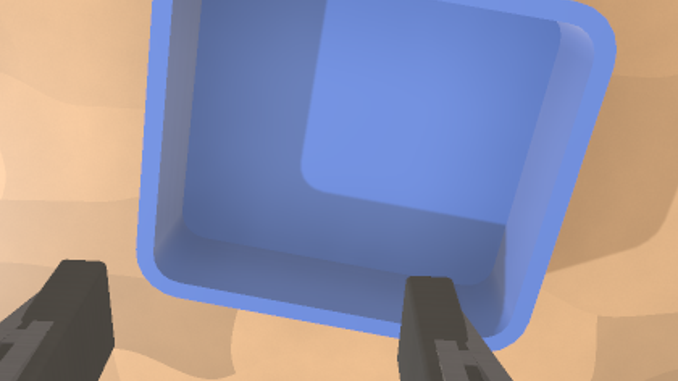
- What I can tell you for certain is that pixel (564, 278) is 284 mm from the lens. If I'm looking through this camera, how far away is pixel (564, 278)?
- 284 mm
